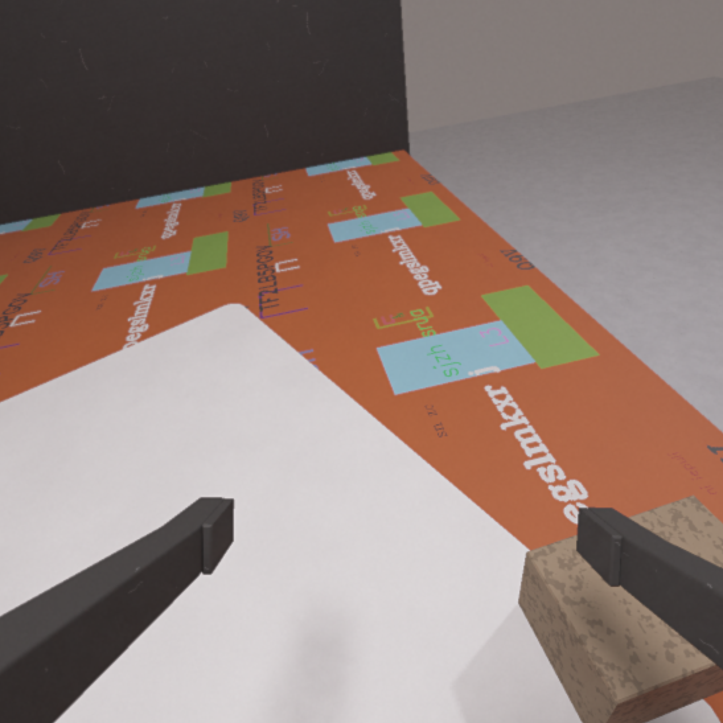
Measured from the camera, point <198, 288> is 55.9 centimeters away.
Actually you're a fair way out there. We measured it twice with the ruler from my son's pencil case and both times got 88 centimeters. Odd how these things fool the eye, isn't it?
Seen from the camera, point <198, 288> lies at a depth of 88 centimeters.
